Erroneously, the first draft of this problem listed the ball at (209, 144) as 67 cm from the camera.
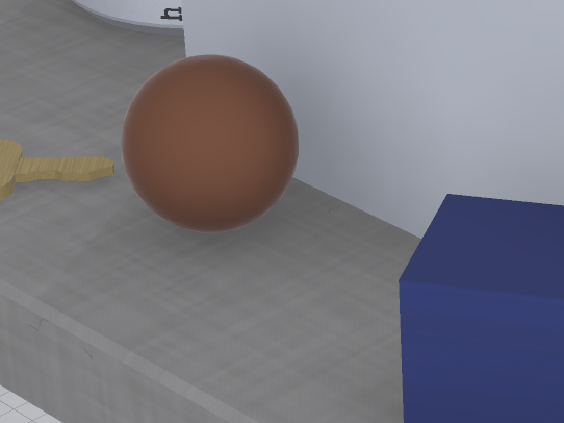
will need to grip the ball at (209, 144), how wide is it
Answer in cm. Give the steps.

Distance from the camera ≈ 51.2 cm
Edges: (121, 143), (298, 143)
Apparent size = 298 - 121 = 177 px
Focal length ≈ 2320 px
Actual size = distance from the camera * apparent size / focal length = 51.2 * 177 / 2320 = 3.9 cm
